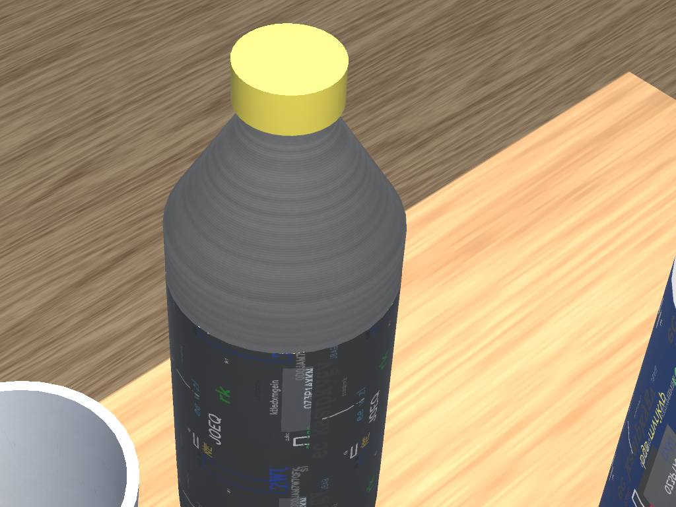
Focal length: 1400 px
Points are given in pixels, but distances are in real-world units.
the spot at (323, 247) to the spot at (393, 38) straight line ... 61.3 inches
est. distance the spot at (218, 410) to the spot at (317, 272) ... 2.5 inches
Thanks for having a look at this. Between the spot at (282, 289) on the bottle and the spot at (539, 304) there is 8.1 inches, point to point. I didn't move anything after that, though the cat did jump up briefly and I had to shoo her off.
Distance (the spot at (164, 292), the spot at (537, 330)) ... 40.6 inches
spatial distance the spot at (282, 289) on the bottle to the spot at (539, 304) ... 8.1 inches
